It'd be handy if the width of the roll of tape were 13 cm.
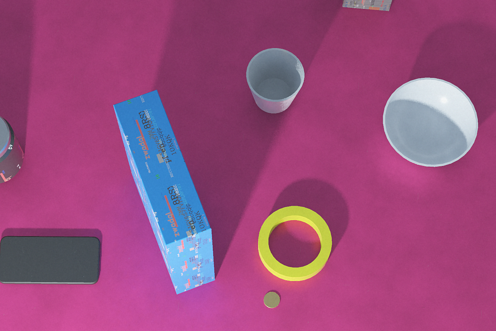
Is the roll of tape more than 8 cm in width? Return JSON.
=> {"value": true}
